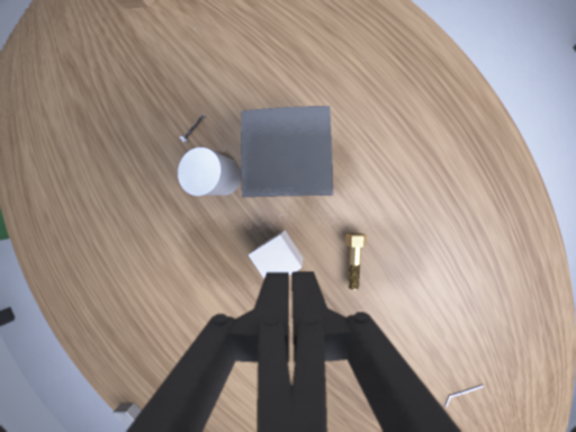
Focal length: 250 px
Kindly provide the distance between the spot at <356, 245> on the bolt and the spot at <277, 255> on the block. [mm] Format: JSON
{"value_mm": 51}
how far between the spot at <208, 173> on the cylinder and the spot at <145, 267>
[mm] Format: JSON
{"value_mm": 117}
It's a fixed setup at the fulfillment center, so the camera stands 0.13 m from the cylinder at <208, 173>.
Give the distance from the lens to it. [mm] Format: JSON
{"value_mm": 130}
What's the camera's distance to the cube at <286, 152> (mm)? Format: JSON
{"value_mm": 119}
